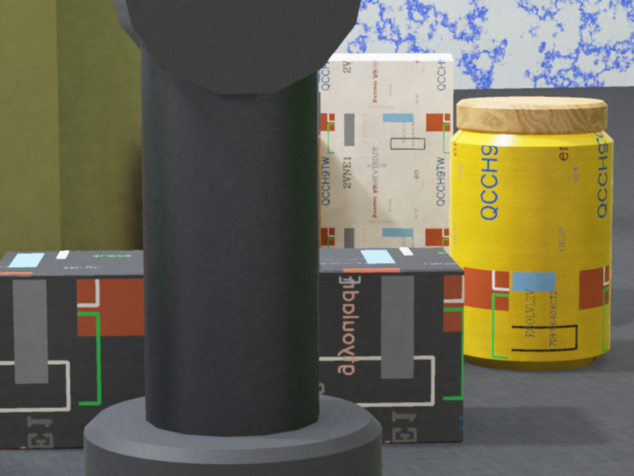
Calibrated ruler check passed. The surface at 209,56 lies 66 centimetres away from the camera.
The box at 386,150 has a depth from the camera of 112 centimetres.
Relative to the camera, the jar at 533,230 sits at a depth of 98 centimetres.
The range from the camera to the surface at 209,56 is 66 centimetres.
